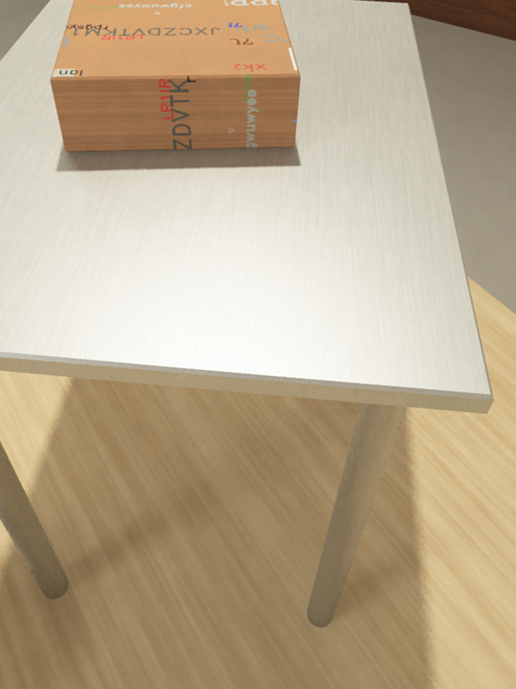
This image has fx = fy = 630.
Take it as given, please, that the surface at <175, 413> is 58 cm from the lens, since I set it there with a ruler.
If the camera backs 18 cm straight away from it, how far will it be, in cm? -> 76
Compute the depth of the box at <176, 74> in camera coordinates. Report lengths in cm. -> 27.2
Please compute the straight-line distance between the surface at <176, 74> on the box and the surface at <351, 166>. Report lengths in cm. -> 9
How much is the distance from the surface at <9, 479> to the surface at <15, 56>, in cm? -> 24.4
